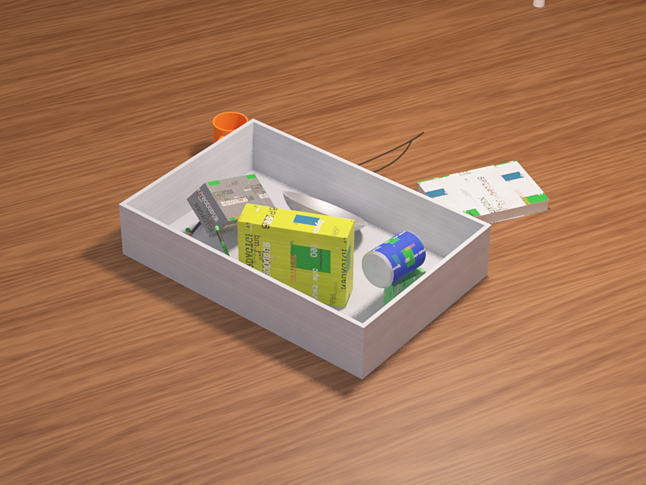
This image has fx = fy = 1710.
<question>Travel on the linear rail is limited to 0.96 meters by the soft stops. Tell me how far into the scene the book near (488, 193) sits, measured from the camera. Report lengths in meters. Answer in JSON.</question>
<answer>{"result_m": 3.52}</answer>
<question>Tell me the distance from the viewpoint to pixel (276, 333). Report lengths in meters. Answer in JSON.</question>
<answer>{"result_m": 3.19}</answer>
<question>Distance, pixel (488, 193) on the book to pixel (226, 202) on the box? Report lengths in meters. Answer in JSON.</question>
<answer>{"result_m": 0.56}</answer>
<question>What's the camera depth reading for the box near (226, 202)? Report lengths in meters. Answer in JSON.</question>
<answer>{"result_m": 3.32}</answer>
